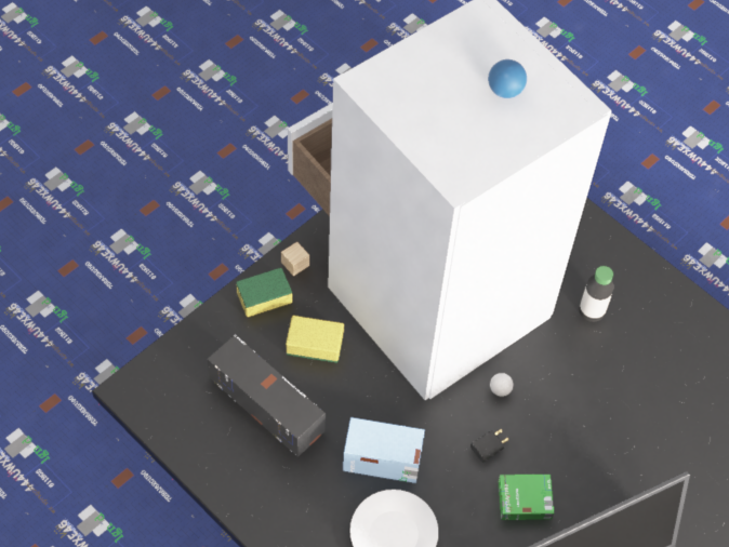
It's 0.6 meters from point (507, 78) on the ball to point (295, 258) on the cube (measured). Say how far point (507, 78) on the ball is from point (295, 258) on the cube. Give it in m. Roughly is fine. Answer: 0.6
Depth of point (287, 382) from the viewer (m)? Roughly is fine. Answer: 2.1
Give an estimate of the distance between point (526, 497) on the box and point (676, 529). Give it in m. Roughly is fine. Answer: 0.2
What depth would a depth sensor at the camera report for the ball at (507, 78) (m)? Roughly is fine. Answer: 1.8
